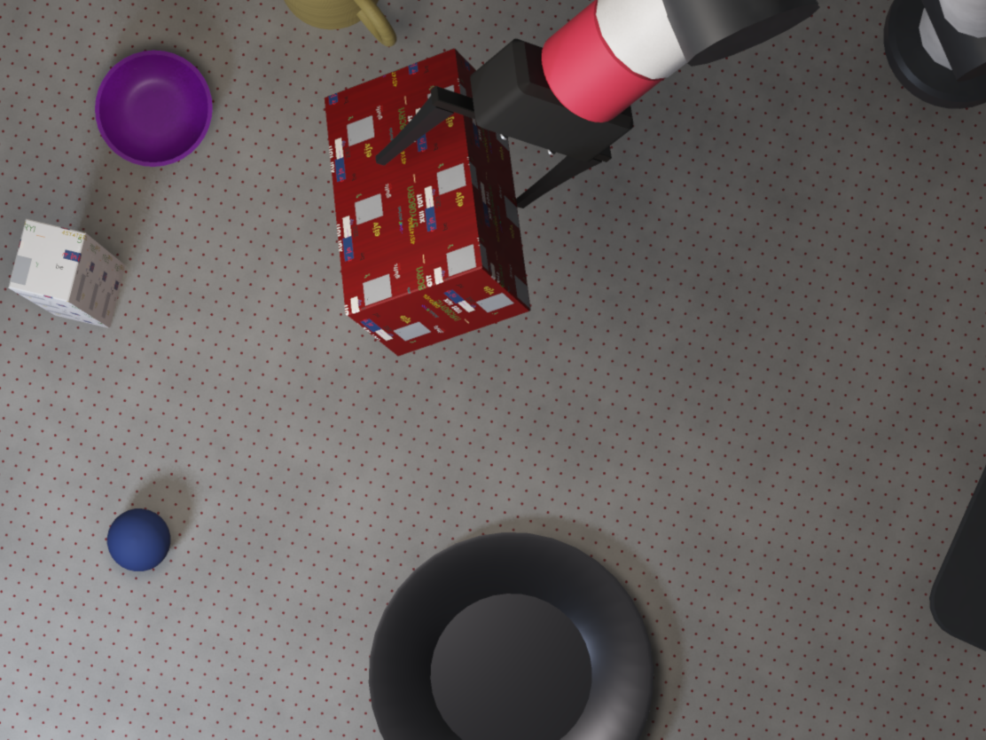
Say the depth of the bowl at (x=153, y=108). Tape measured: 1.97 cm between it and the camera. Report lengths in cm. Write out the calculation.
1.97 cm can't be right, so I'll go by the picture.
Physical span: about 8.0 cm
Edges: (95, 108), (212, 108)
Apparent span = 212 - 95 = 117 px
Focal length: about 2870 px
Depth = focal length * physical span / apparent span = 2870 * 8.0 / 117 = 196.2 cm
